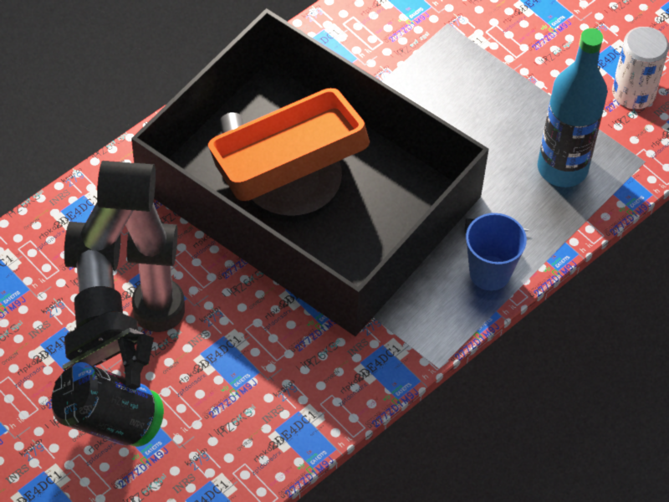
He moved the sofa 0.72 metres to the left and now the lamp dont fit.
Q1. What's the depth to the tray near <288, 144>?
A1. roughly 2.71 metres

